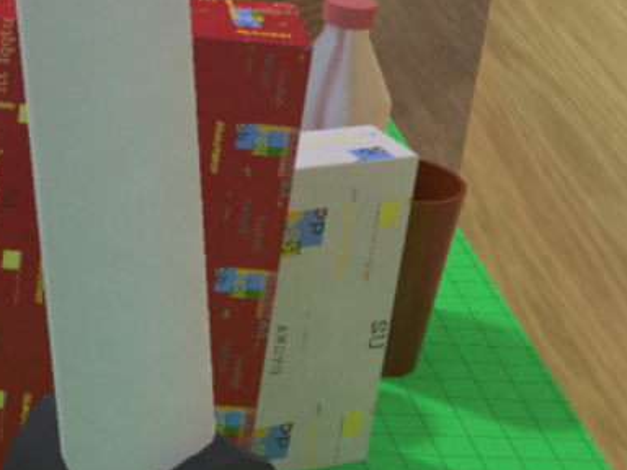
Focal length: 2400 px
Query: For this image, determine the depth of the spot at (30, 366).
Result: Roughly 1105 millimeters.
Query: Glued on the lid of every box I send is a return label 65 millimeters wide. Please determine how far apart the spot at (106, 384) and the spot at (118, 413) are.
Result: Just about 13 millimeters.
